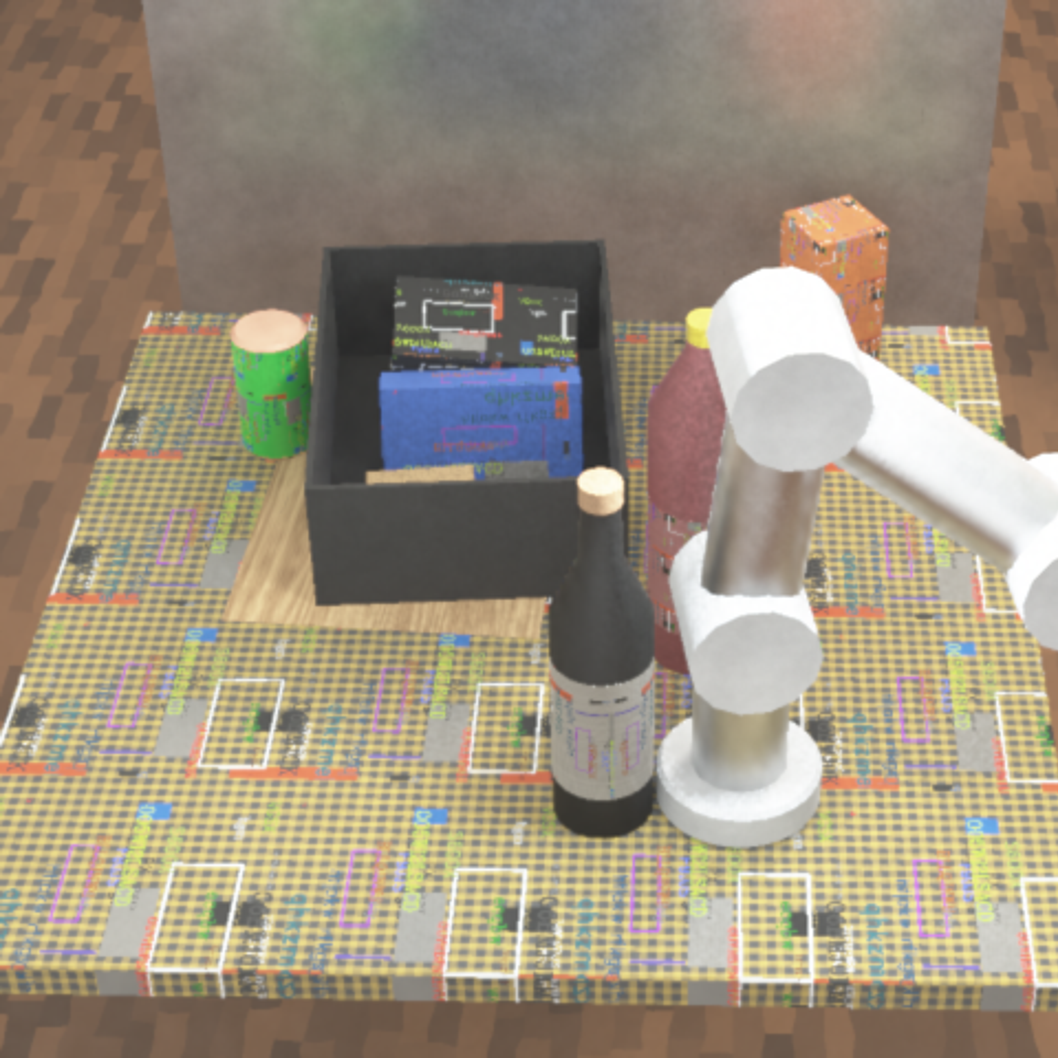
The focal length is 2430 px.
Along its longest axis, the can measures 0.13 m.
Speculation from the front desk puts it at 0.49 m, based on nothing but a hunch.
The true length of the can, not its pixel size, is 0.13 m.
